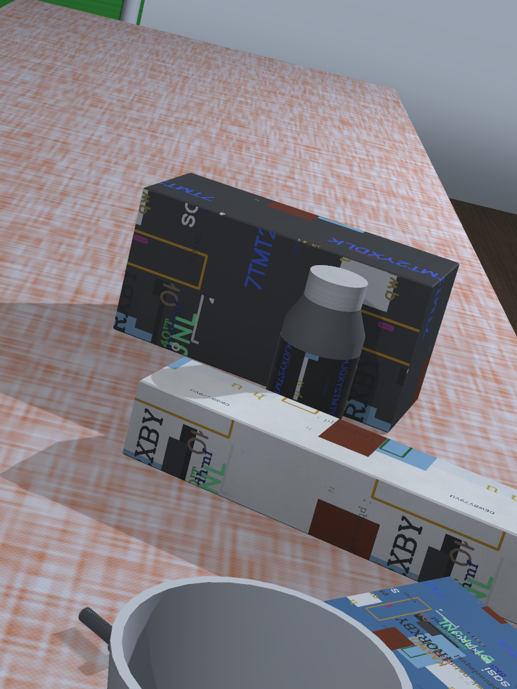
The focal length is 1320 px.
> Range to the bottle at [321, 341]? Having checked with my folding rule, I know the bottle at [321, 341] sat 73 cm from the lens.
73 cm.
